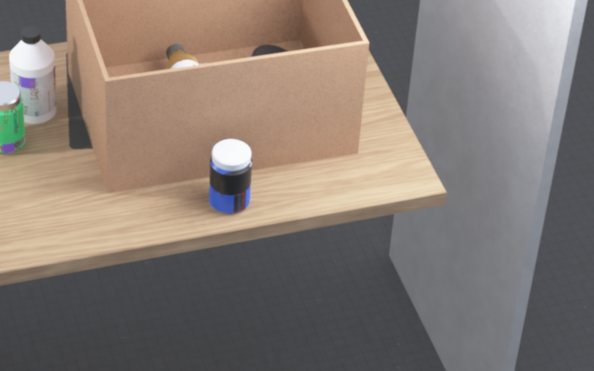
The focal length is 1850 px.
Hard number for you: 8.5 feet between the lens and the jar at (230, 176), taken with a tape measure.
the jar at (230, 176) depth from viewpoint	8.5 feet
